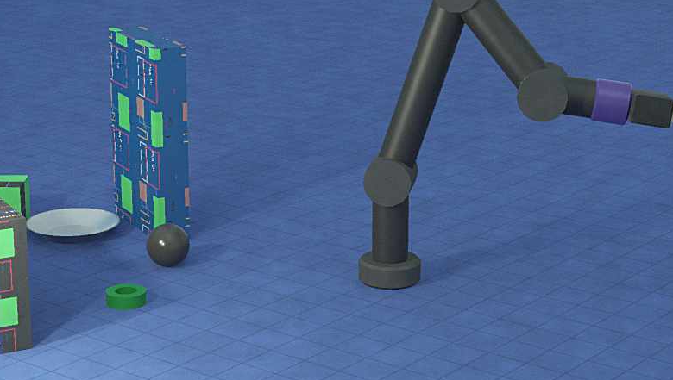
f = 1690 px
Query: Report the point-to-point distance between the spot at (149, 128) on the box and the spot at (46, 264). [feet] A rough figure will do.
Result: 1 ft.
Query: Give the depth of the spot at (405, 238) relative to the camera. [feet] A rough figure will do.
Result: 8 ft.
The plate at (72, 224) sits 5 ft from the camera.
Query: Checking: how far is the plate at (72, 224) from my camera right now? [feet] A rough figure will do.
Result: 5 ft.
